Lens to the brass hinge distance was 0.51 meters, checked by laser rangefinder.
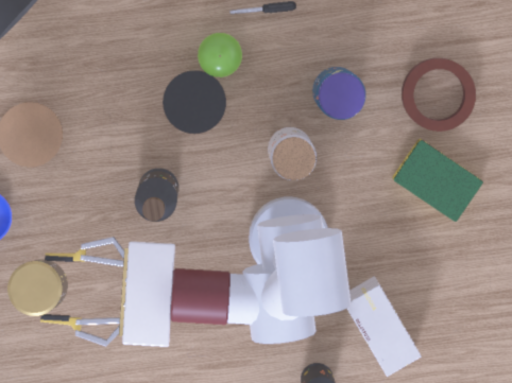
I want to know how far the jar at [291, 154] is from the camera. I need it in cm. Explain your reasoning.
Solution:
Actual size ≈ 6.2 cm
Endpoints: (271, 164), (311, 144)
Apparent size = √((311 - 271)² + (164 - 144)²) = 45 px
Focal length ≈ 1710 px
Depth = focal length · actual size / apparent size = 1710 · 6.2 / 45 = 235.6 cm
